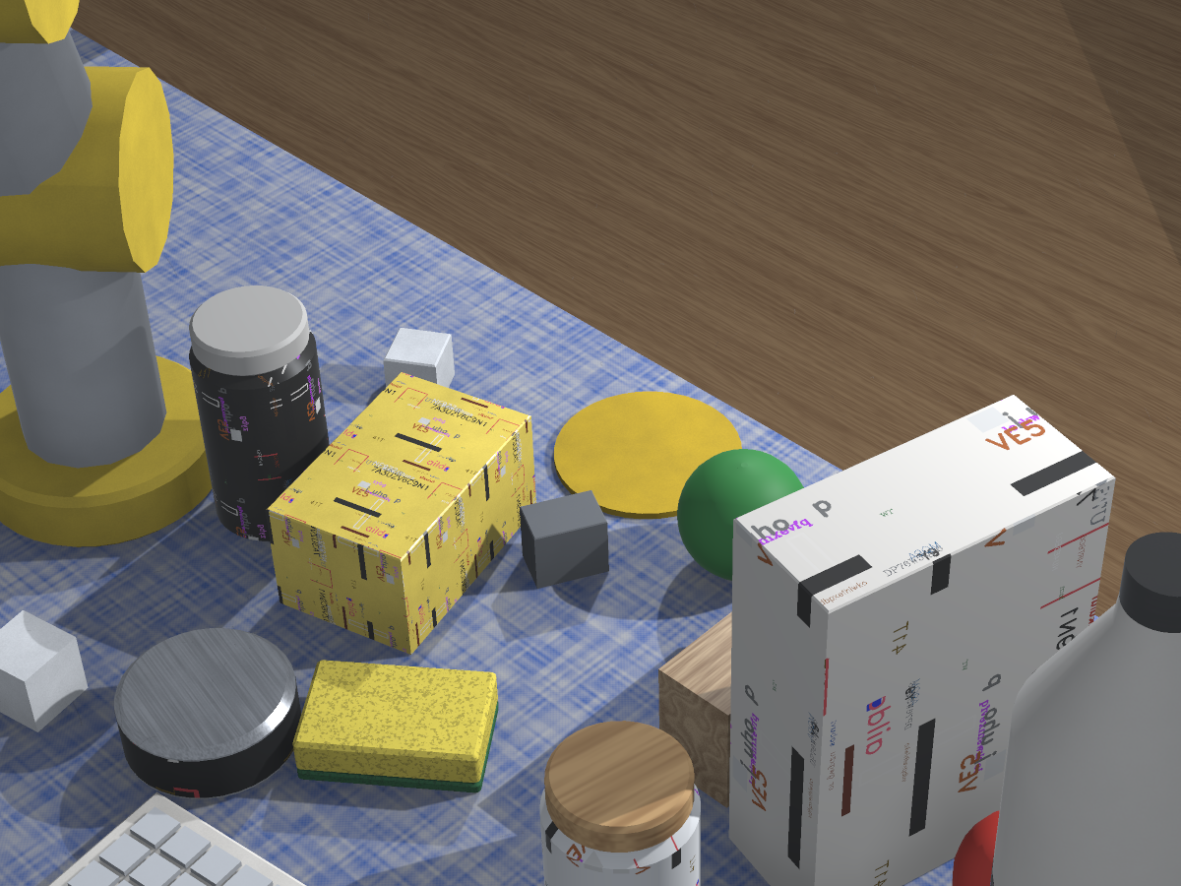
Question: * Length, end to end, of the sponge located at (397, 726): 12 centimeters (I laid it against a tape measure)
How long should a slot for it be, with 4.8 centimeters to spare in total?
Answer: Going by the figure you gave, it's 16.8 centimeters.

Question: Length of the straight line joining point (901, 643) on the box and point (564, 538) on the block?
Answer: In the real scene, point (901, 643) on the box and point (564, 538) on the block are separated by 37.4 centimeters, point to point.

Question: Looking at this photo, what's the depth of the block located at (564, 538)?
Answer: The camera depth at the block located at (564, 538) is 156.3 centimeters.

